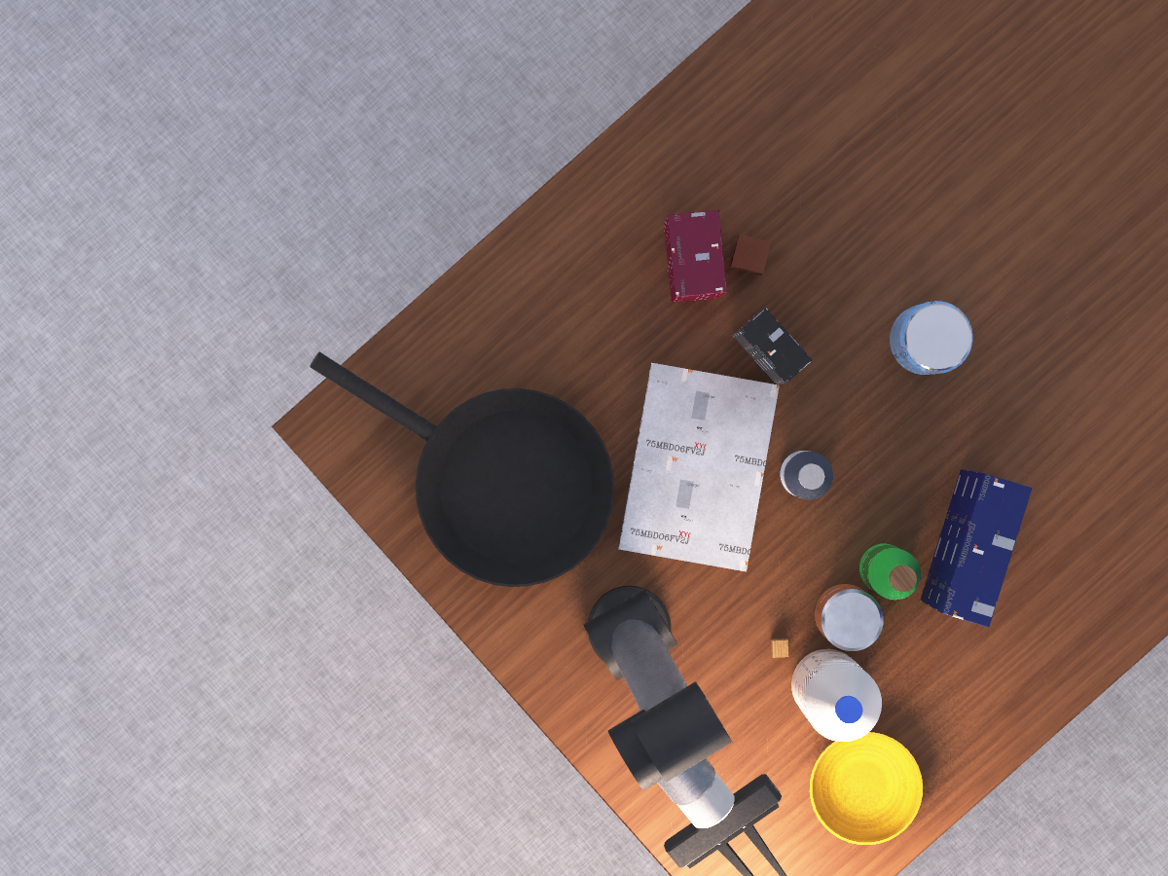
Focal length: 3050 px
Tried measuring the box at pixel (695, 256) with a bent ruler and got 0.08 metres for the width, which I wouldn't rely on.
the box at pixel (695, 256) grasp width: 0.06 metres.
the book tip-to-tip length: 0.23 metres.
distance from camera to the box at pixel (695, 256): 3.55 metres.
